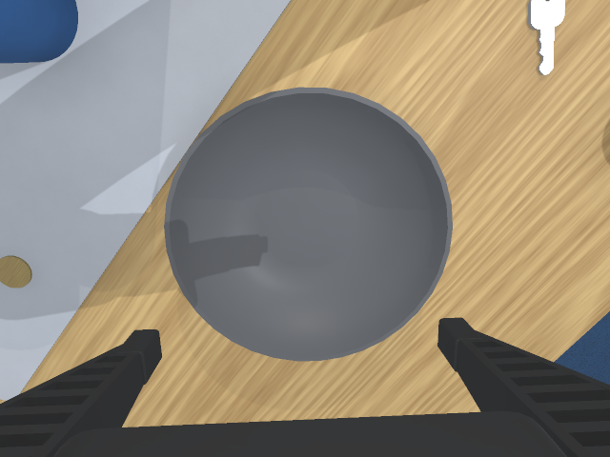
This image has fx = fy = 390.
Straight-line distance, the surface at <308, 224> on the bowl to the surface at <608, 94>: 21.4 centimeters.
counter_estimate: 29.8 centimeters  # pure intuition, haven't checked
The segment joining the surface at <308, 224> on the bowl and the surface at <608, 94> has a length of 21.4 centimeters.
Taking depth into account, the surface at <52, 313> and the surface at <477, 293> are 31.8 centimeters apart.
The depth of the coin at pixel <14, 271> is 27.7 centimeters.
